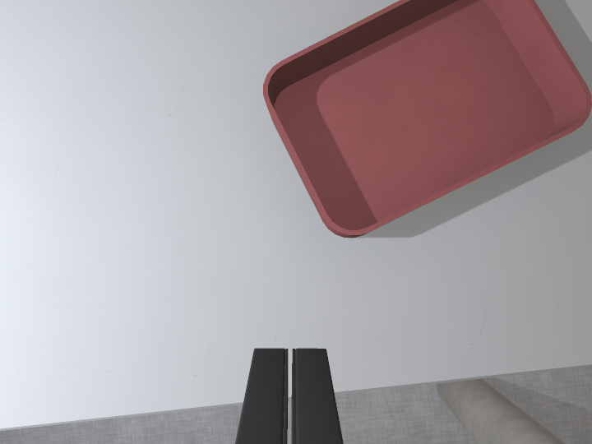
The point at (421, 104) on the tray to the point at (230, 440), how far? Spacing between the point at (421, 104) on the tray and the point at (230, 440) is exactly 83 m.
It looks closer to 83 centimetres, so I'd double-check that 83 m.
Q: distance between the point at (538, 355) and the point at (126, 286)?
about 24.7 centimetres
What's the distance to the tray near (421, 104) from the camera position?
about 22.4 centimetres
